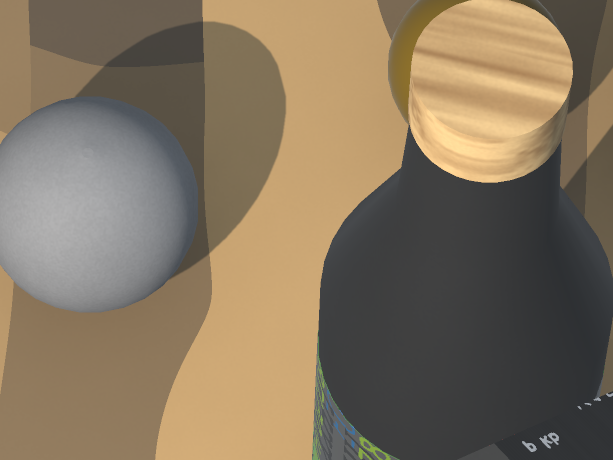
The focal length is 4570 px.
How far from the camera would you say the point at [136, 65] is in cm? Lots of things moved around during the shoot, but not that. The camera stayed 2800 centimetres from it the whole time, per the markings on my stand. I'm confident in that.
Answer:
That 2800 centimetres doesn't fit this picture. I'd estimate 111.2 centimetres.
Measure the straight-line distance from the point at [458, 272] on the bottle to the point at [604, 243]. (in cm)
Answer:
about 20.8 centimetres
